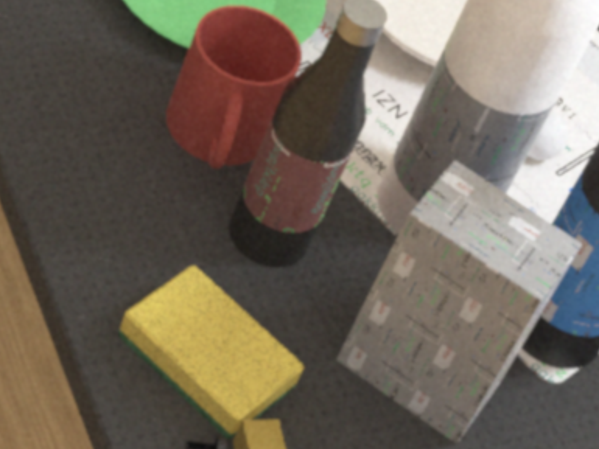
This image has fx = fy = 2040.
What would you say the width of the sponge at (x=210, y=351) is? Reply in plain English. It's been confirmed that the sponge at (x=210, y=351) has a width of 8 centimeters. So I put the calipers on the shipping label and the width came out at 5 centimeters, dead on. Using the given value, 8 centimeters.
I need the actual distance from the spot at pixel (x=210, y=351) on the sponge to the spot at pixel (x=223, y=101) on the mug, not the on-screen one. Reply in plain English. It comes to 22 centimeters.
